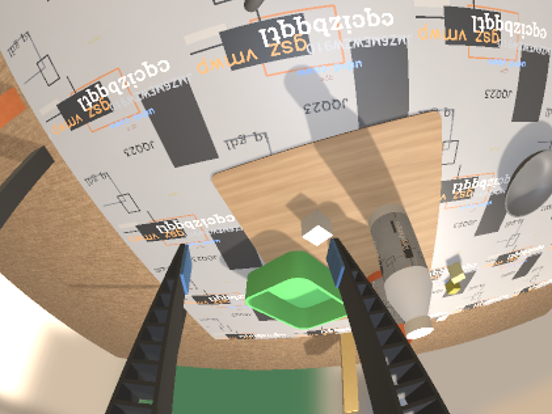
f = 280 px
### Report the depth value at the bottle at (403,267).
0.273 m

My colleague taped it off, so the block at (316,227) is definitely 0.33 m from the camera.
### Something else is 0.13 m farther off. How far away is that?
0.46 m

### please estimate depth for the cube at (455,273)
0.425 m

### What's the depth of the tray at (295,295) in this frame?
0.491 m

